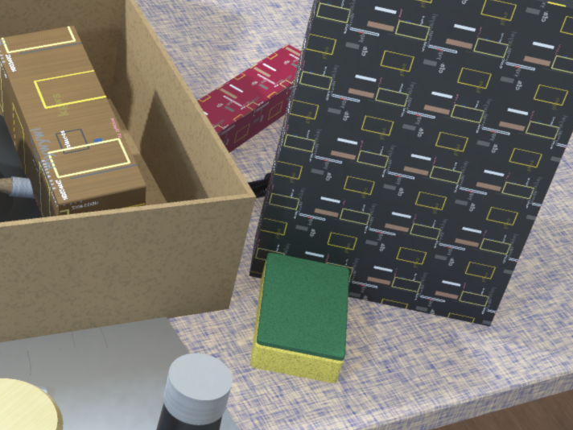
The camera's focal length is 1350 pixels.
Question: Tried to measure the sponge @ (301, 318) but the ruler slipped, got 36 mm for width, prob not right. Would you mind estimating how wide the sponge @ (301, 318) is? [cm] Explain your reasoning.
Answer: Depth: about 107.4 cm
Edges: (256, 309), (346, 326)
Size in the image = sqrt((346 - 256)^2 + (326 - 309)^2) = 92 px
Physical size = depth * size in the image / focal length = 107.4 * 92 / 1350 = 7.3 cm
